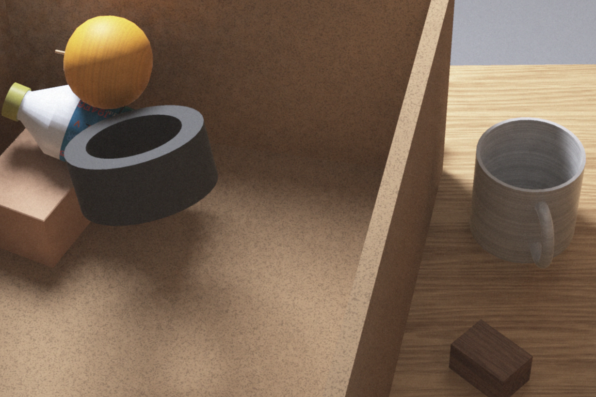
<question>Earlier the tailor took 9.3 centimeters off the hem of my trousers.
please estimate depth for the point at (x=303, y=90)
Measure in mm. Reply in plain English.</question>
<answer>Its depth is about 1274 millimetres.</answer>
